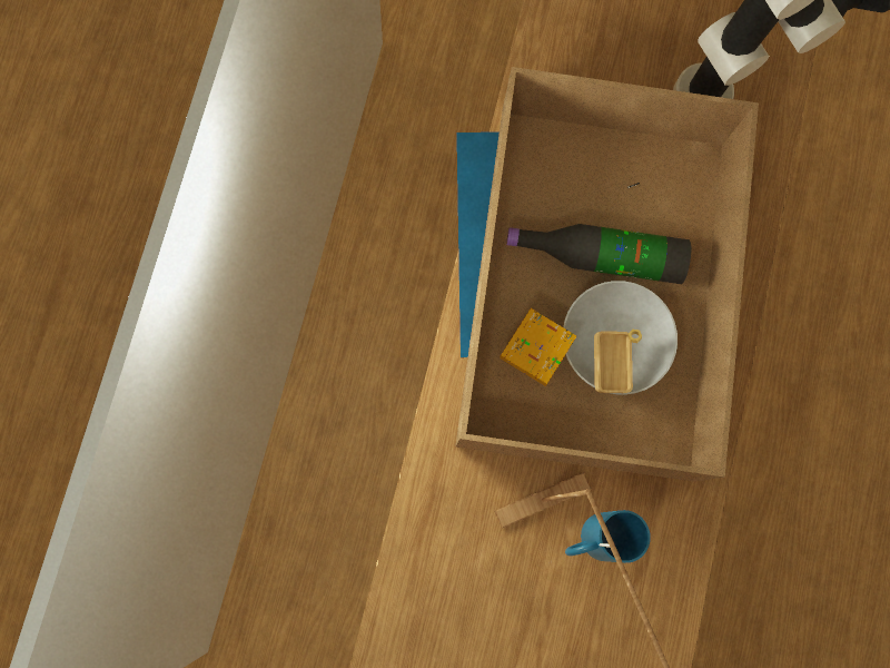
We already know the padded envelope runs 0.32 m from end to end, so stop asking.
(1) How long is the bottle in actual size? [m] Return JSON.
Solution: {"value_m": 0.3}
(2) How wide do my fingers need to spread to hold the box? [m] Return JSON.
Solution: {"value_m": 0.09}
